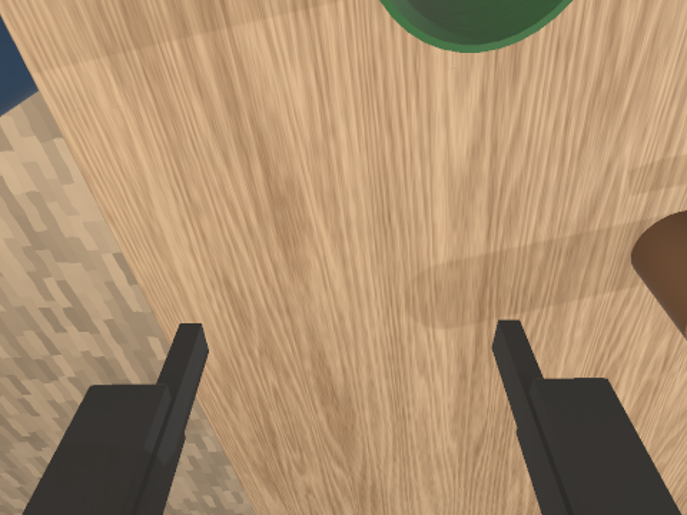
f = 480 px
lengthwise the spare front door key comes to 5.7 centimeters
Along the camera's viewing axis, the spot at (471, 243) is 36.9 centimeters out.
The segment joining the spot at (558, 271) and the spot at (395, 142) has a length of 17.7 centimeters.
